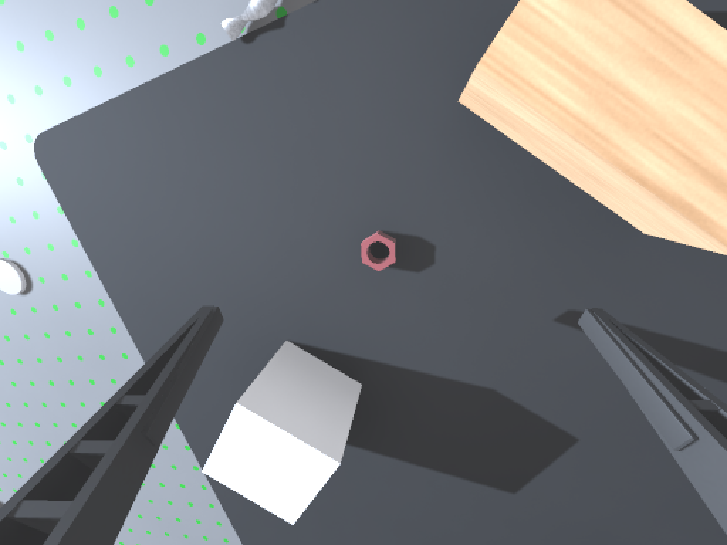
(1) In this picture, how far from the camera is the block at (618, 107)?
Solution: about 6.5cm
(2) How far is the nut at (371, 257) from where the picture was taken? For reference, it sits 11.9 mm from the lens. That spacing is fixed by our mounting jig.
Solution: It looks closer to 11.9cm, so I'd double-check that 11.9 mm.
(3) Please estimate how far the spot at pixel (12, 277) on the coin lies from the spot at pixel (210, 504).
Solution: about 17.4cm
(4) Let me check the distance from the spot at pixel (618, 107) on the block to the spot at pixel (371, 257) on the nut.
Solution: about 8.1cm
